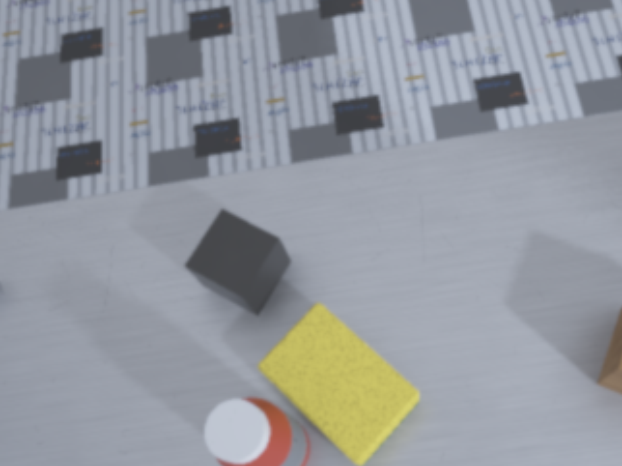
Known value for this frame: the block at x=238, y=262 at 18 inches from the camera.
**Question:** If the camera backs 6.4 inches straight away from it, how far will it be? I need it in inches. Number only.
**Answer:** 24.4

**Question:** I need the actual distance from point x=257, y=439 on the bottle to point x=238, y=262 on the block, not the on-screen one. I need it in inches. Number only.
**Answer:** 5.5

